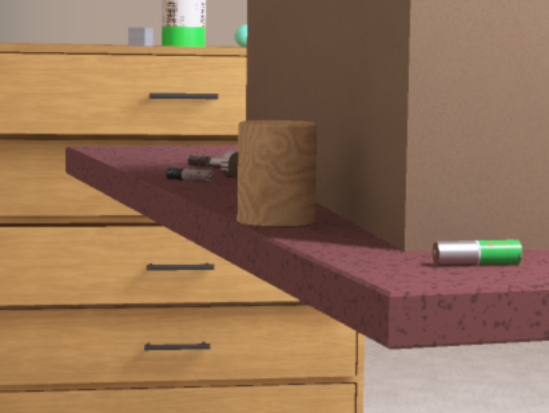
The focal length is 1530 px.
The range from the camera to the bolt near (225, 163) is 135 cm.
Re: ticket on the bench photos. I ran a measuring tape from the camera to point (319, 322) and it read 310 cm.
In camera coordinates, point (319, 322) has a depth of 310 cm.
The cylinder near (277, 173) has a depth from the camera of 104 cm.
